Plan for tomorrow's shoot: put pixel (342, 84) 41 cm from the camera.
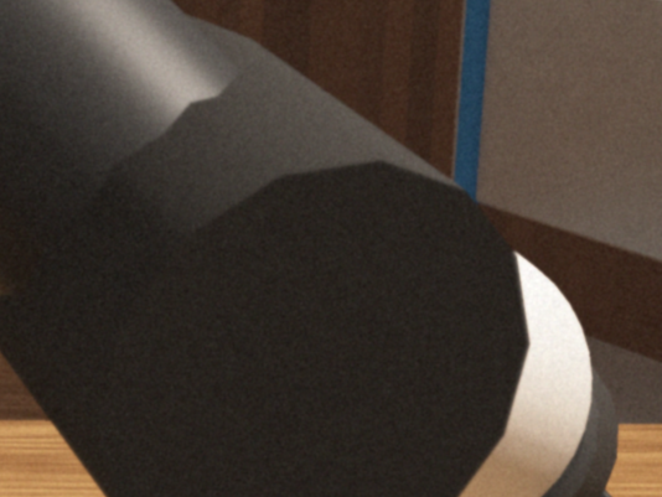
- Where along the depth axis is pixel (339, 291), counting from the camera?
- I'd estimate 30.6 cm.
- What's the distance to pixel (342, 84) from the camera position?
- Approximately 322.8 cm.
